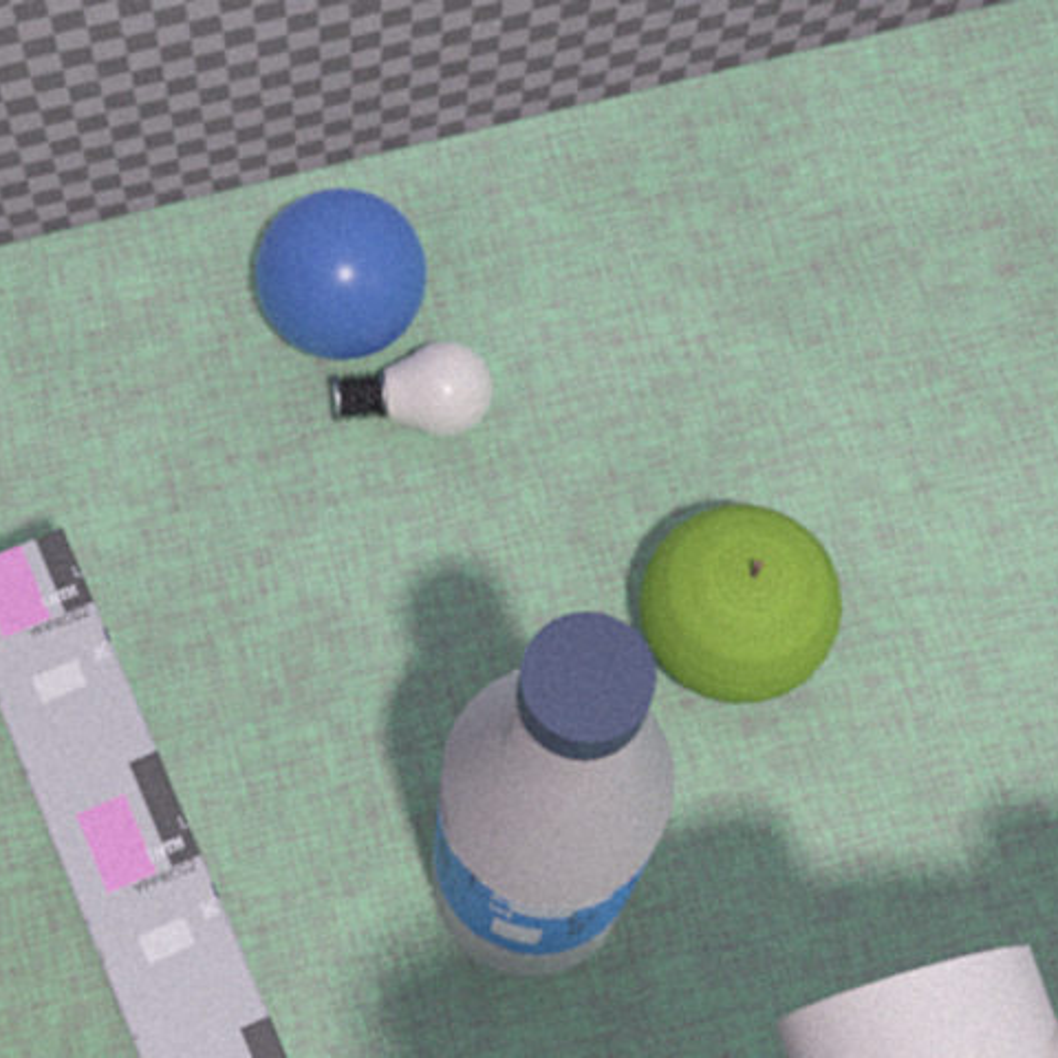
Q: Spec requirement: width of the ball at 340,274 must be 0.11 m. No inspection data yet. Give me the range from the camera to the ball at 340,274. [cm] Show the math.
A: Real size ≈ 5.5 cm
Edges: (280, 213), (402, 334)
Apparent size = √((402 - 280)² + (334 - 213)²) = 172 px
Focal length ≈ 2330 px
Depth = focal length × real size / apparent size = 2330 × 5.5 / 172 = 74.5 cm
